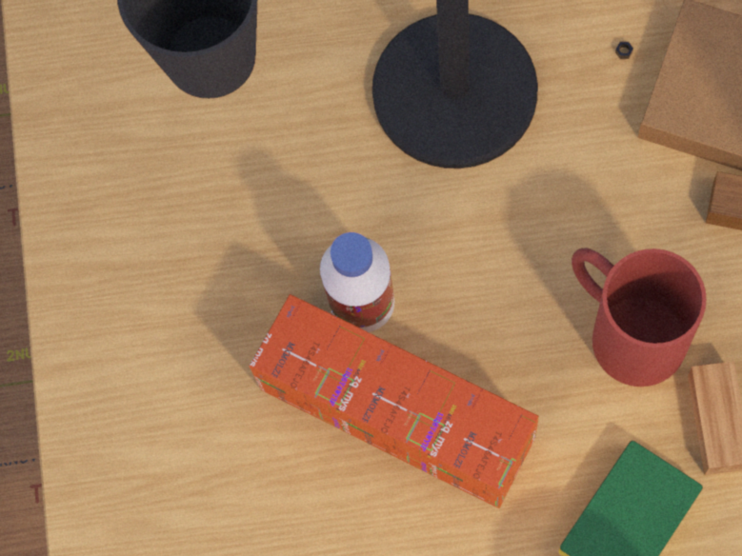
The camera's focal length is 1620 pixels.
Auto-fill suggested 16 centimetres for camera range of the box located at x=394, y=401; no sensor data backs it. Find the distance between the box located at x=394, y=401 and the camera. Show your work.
Real span ≈ 7.9 cm
Edge pixels: (370, 445), (415, 355)
Apparent span = √((415 - 370)² + (445 - 355)²) = 101 px
Distance from the camera = focal length · real span / apparent span = 1620 · 7.9 / 101 = 126.7 cm
